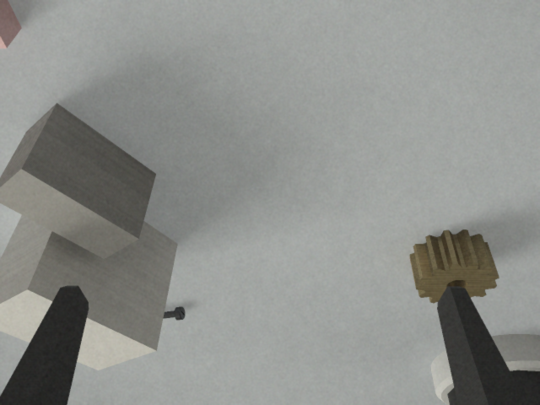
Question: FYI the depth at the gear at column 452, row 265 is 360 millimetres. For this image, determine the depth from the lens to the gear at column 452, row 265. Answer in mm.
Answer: 360 millimetres

